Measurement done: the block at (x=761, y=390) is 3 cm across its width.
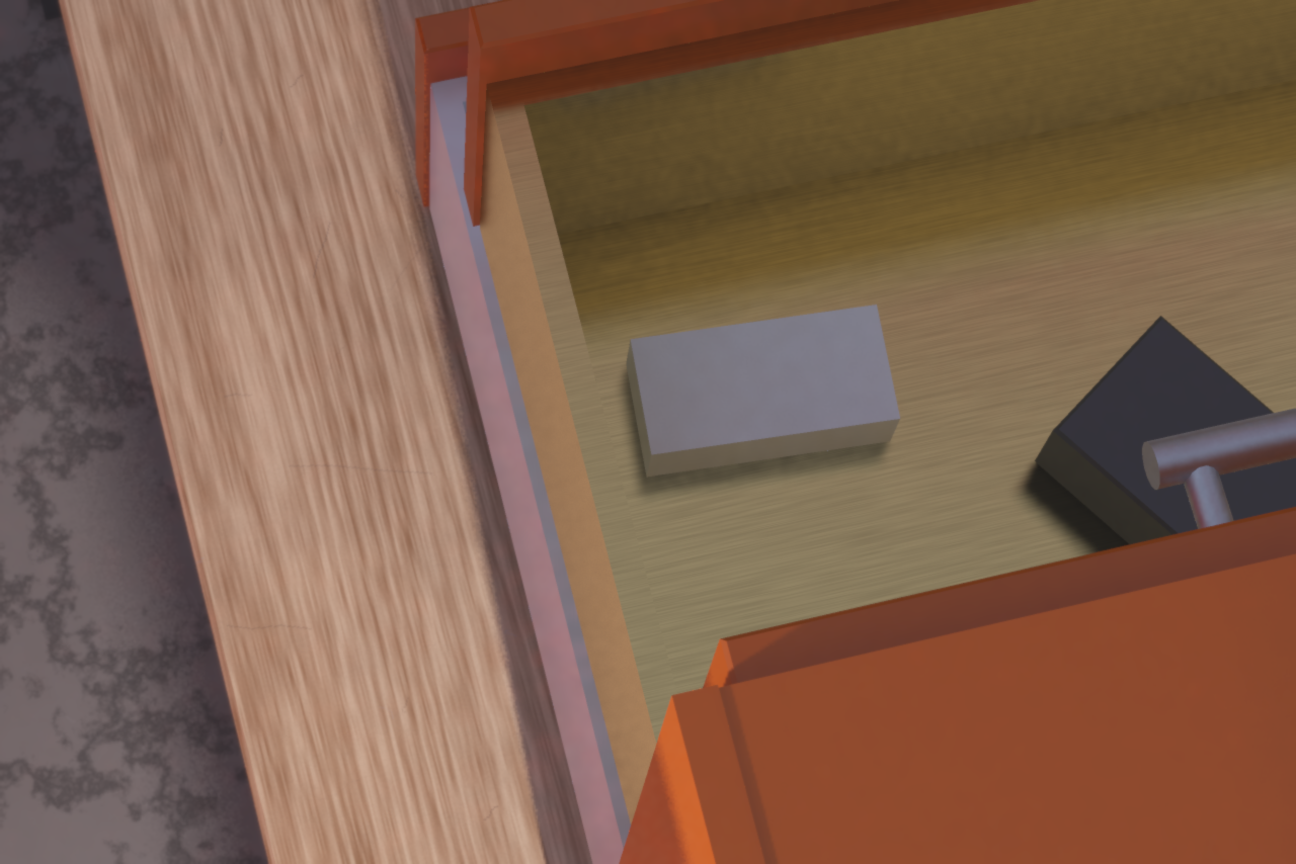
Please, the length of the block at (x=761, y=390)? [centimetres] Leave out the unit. 5.7
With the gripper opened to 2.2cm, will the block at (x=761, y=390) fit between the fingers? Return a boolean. false
